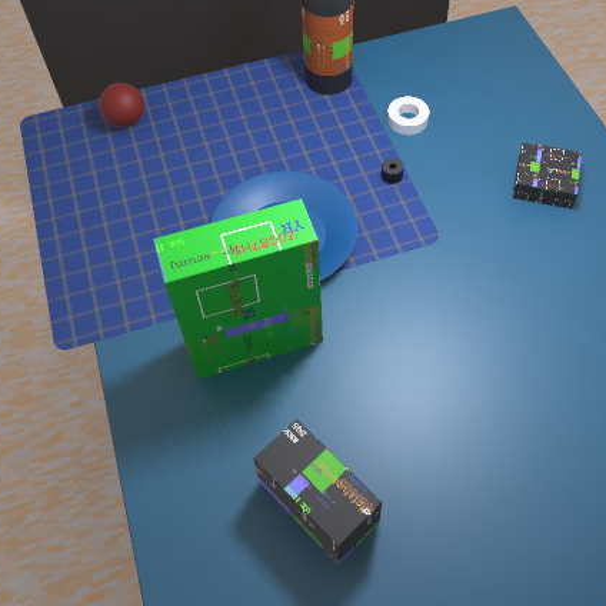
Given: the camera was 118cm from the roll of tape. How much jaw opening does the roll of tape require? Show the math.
Distance from the camera ≈ 118.0 cm (given)
Endpoints: (388, 115), (428, 115)
Size in the image = 428 - 388 = 40 px
Focal length ≈ 780 px
True size = distance from the camera × size in the image / focal length = 118.0 × 40 / 780 = 6.1 cm
